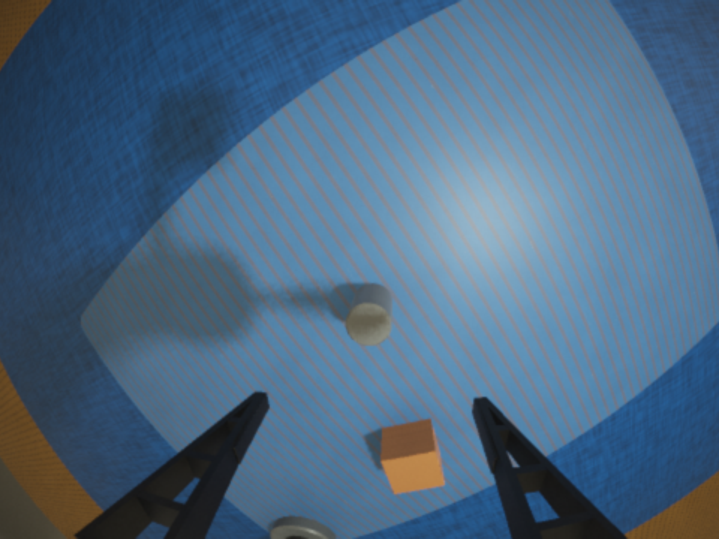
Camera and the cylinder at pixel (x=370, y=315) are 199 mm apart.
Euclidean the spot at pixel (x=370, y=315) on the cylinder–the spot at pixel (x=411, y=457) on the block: 118 mm
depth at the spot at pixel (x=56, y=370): 314 mm
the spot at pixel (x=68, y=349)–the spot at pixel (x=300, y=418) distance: 296 mm
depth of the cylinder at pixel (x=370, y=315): 199 mm
